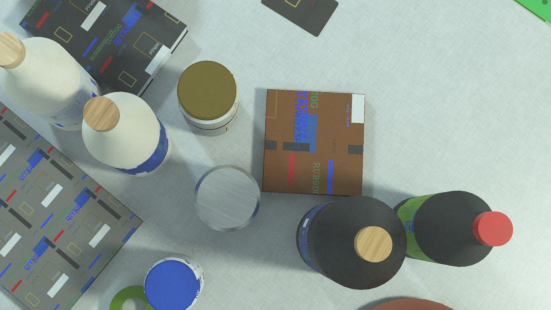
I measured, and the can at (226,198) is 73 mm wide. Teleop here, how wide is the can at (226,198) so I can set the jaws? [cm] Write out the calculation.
True span = 7.3 cm (given)
There's nothing to calculate: the width is 7.3 cm.
